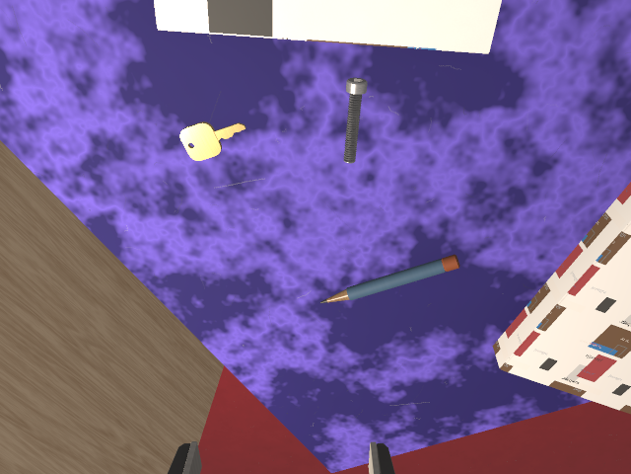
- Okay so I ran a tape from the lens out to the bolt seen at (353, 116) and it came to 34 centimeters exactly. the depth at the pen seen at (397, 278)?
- ~41.4 centimeters.
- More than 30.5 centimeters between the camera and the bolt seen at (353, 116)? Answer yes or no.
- Yes.
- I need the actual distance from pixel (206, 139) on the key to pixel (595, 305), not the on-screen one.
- ~33.9 centimeters.
